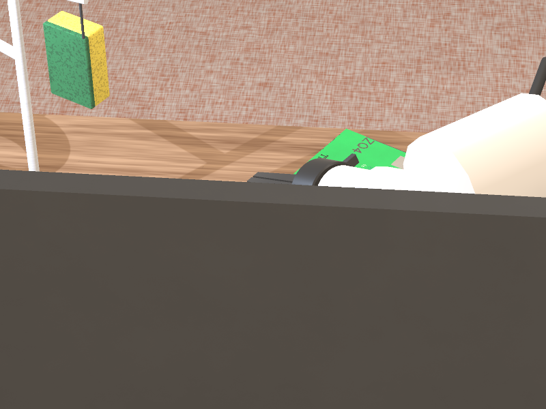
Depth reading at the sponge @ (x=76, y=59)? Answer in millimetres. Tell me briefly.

Somewhere near 1750 millimeters.

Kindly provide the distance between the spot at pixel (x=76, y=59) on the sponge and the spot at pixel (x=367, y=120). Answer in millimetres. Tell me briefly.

Looks like 1569 millimeters.

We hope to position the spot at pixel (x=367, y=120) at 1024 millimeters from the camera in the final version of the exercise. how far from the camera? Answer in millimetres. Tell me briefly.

Roughly 3273 millimeters from the viewpoint.

